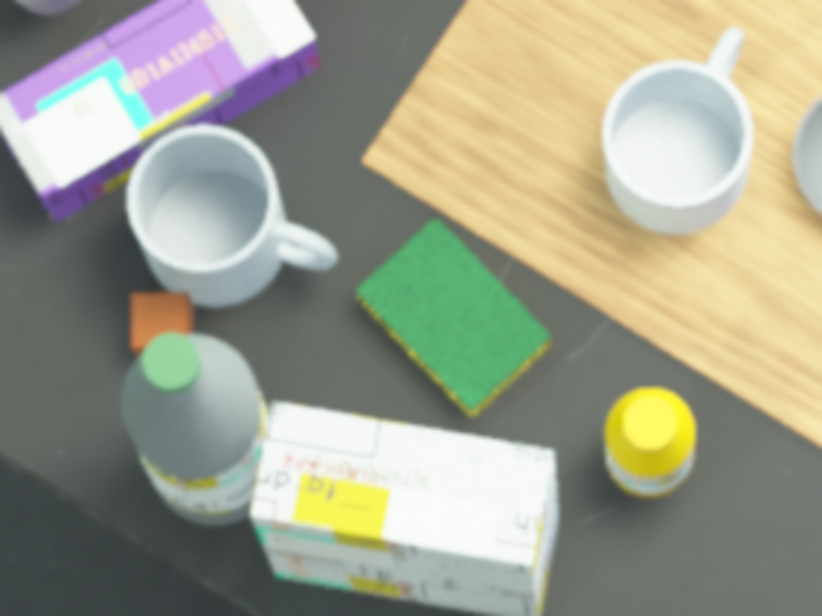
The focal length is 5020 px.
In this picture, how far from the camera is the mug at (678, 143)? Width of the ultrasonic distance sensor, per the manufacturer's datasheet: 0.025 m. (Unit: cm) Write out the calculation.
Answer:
Real size ≈ 8.9 cm
Opposite edges: (605, 141), (750, 127)
Size in the image = √((750 - 605)² + (141 - 127)²) = 146 px
Distance from the camera = focal length × real size / size in the image = 5020 × 8.9 / 146 = 306.0 cm
